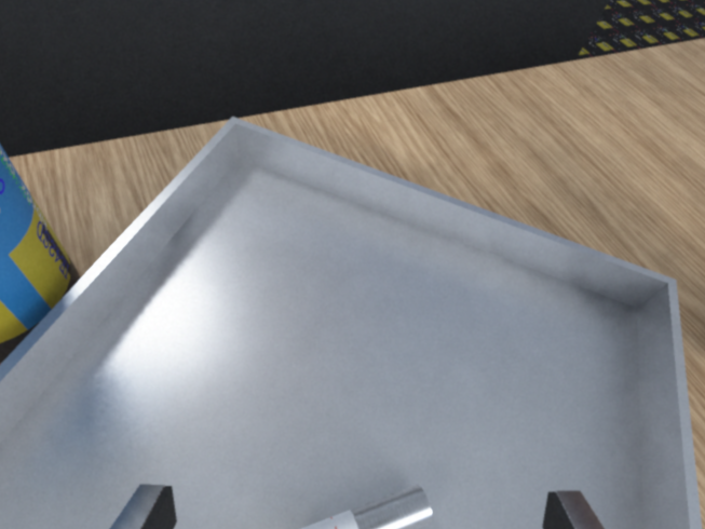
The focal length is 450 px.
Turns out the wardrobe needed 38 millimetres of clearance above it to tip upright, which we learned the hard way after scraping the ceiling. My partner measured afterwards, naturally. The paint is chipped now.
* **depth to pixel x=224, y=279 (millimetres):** 235
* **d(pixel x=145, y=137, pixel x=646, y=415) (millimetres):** 324
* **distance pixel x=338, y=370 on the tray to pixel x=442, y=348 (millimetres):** 54
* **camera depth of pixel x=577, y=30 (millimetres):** 816
